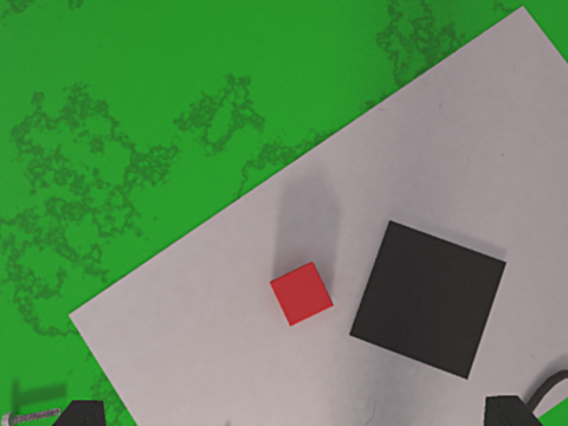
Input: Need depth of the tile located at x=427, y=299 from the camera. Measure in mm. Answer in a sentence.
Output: The camera is separated from the tile located at x=427, y=299 by 339mm.
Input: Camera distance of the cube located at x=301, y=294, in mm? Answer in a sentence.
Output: The distance from the camera to the cube located at x=301, y=294 is 316mm.
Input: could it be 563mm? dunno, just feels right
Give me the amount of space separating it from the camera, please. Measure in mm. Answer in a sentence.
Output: The cube located at x=301, y=294 has a depth from the camera of 316mm.
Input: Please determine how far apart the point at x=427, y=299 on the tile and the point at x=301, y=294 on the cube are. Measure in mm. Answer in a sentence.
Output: The direct distance between the point at x=427, y=299 on the tile and the point at x=301, y=294 on the cube works out to 89mm.
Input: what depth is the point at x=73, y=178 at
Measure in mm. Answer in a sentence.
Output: The z-distance from the camera to the point at x=73, y=178 is 359mm.
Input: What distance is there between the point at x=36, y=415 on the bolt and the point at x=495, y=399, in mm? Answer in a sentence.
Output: The distance from the point at x=36, y=415 on the bolt to the point at x=495, y=399 is 314mm.
